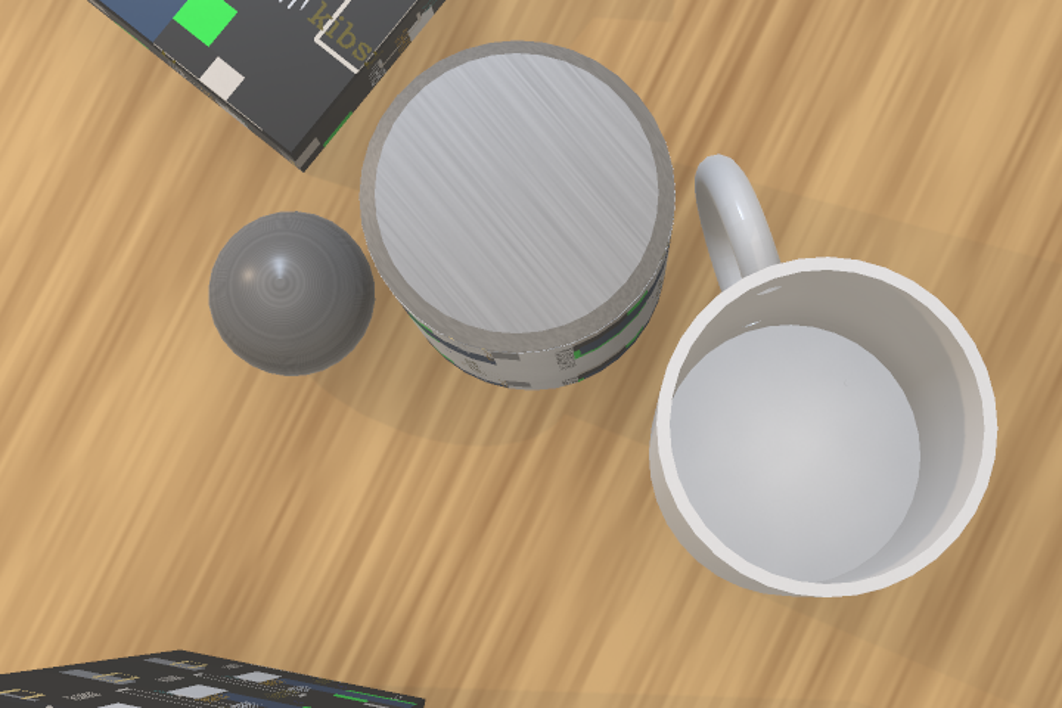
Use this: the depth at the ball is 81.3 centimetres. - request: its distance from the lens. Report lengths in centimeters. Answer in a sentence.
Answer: That's 81.3 centimetres.
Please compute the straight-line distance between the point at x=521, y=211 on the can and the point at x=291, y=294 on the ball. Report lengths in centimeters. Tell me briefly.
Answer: Straight line: 12.4 centimetres.
